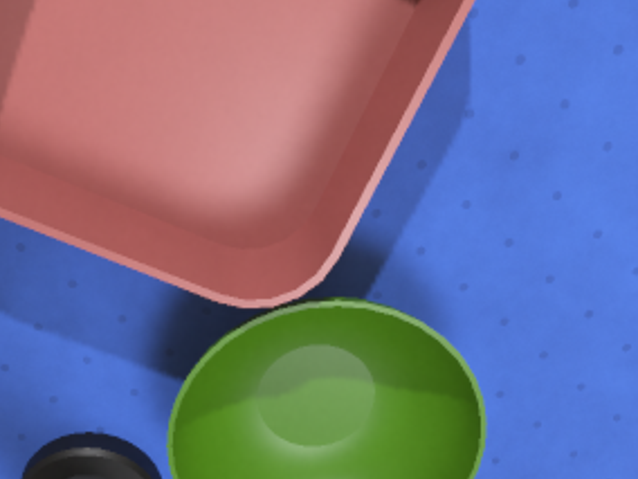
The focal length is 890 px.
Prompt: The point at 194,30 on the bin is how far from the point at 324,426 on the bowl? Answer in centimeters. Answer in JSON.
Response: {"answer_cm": 23.6}

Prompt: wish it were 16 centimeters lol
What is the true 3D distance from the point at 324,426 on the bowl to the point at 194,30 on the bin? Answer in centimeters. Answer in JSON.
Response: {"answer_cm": 23.6}

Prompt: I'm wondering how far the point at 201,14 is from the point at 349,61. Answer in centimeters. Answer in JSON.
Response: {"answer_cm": 7.5}

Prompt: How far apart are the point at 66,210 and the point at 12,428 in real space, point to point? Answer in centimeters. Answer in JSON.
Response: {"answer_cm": 16.3}

